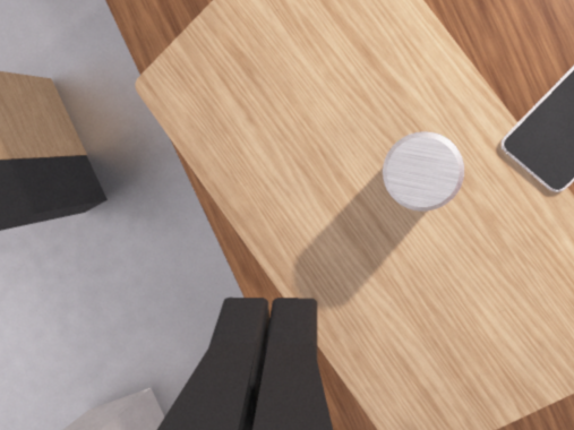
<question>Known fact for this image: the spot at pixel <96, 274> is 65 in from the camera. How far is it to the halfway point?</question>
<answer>32.5 in</answer>
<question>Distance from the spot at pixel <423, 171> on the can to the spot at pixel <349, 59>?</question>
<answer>6.5 in</answer>
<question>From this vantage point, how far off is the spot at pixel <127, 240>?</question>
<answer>62.2 in</answer>
